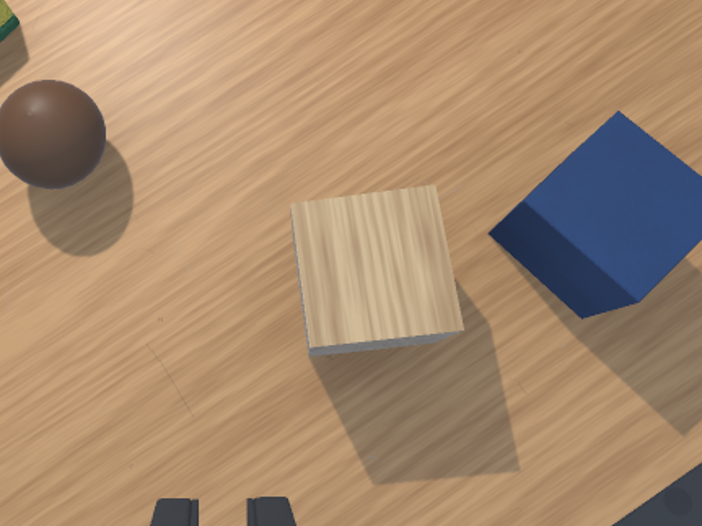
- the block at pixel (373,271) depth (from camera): 8 inches
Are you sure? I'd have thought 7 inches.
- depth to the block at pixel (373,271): 8 inches
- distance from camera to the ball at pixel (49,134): 8 inches
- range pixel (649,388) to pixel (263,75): 7 inches
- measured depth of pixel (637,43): 11 inches
